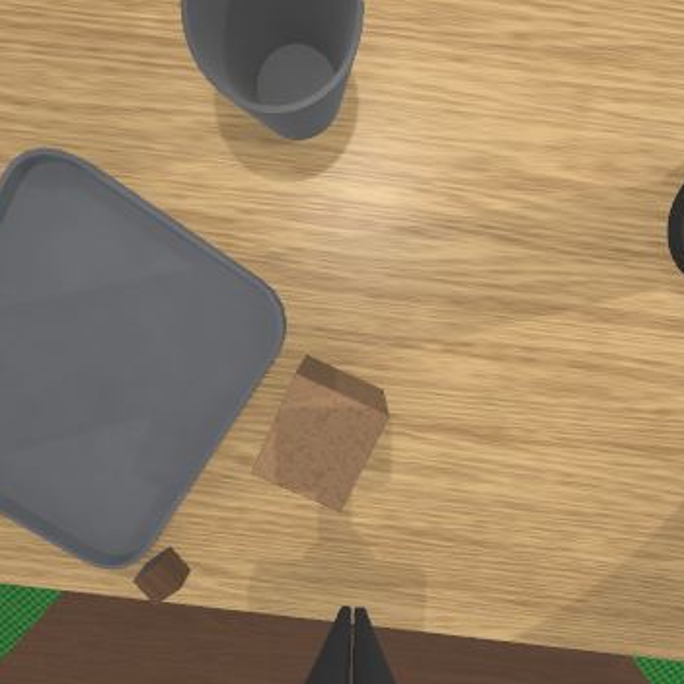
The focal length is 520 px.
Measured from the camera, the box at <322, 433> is 31.3 cm away.
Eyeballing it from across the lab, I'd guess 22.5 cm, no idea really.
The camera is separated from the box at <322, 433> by 31.3 cm.
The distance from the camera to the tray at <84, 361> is 38.3 cm.
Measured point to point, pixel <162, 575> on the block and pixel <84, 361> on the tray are 17.1 cm apart.
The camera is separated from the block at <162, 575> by 37.9 cm.
